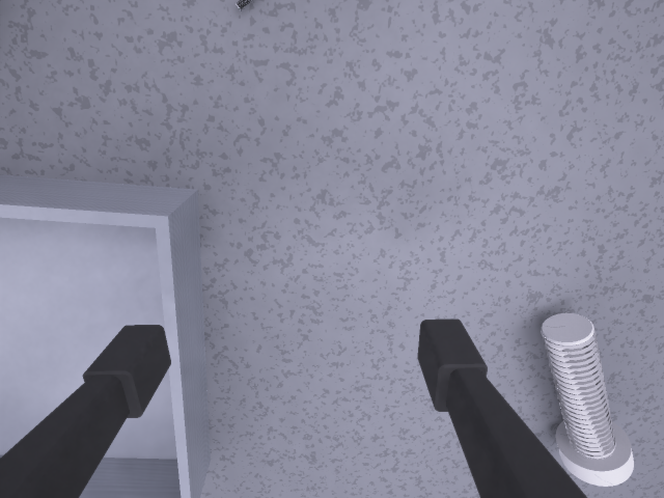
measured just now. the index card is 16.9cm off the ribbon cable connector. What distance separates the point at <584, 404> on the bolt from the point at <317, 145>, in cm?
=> 15.9cm
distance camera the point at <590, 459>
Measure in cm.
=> 18.1cm
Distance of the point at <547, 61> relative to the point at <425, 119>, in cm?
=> 4.5cm
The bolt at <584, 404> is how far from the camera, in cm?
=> 16.6cm
